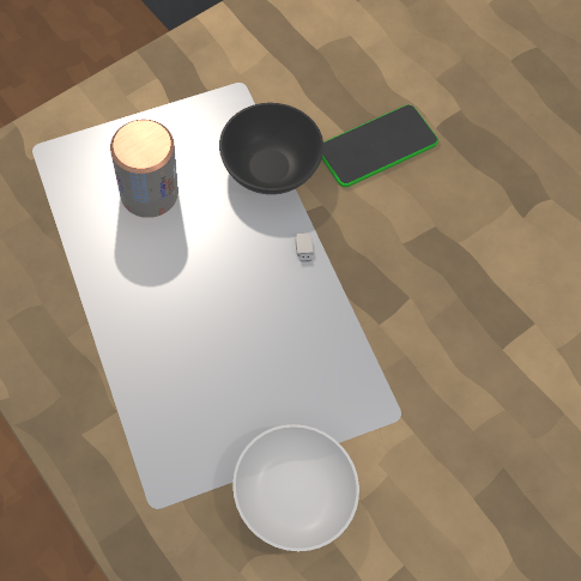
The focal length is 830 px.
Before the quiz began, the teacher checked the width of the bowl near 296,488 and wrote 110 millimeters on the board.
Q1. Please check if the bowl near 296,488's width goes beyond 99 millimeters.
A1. yes

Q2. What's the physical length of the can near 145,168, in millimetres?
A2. 103 millimeters

